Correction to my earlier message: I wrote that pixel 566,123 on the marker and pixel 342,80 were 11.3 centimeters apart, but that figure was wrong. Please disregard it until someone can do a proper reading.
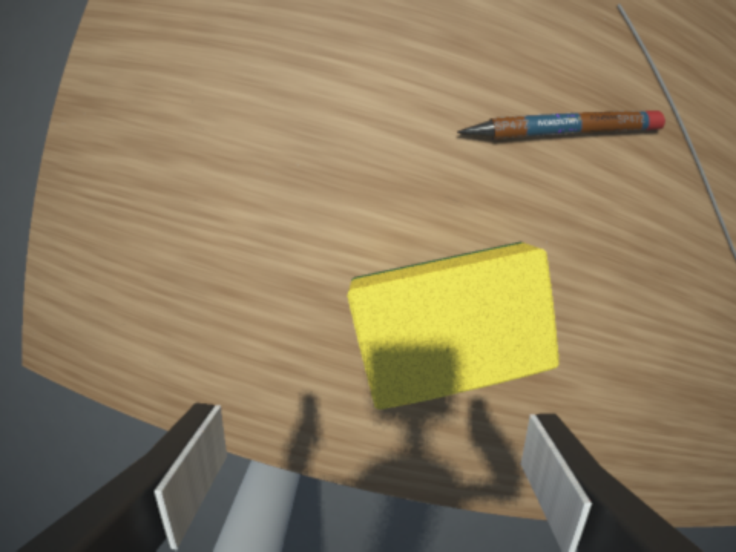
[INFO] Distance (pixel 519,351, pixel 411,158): 12.4 centimeters
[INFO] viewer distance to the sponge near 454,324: 23.1 centimeters
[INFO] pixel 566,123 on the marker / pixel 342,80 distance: 13.3 centimeters
